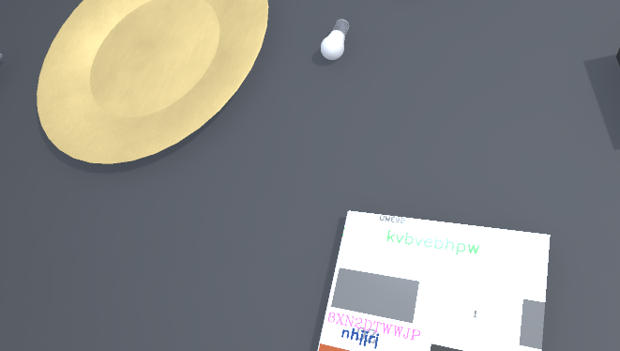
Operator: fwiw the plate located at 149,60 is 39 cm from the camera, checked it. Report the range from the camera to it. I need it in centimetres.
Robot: 39
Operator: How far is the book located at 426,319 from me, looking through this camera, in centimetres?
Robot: 23.8
